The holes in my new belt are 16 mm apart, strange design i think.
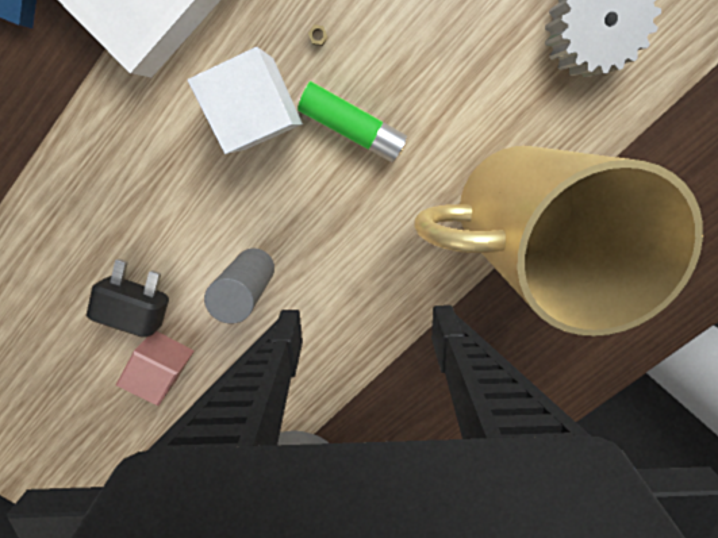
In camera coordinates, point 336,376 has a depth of 316 mm.
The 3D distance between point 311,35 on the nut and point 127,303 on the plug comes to 201 mm.
